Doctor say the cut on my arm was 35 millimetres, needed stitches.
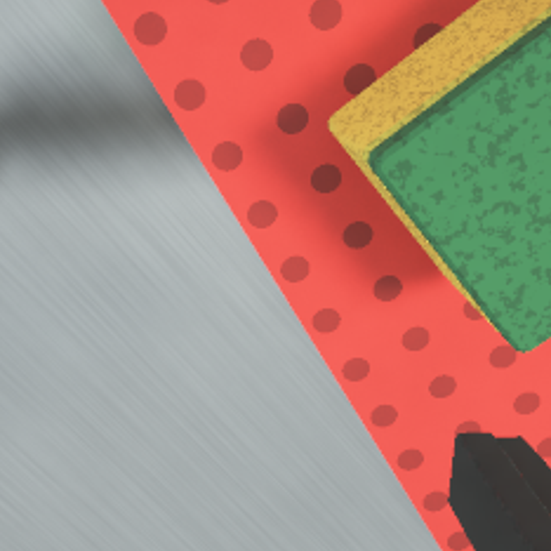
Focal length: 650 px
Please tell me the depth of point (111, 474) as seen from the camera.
The range from the camera to point (111, 474) is 206 millimetres.
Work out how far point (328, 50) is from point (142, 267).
Point (328, 50) and point (142, 267) are 74 millimetres apart.
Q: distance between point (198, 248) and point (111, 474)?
Between point (198, 248) and point (111, 474), the distance is 79 millimetres.
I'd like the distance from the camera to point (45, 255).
Seen from the camera, point (45, 255) lies at a depth of 168 millimetres.
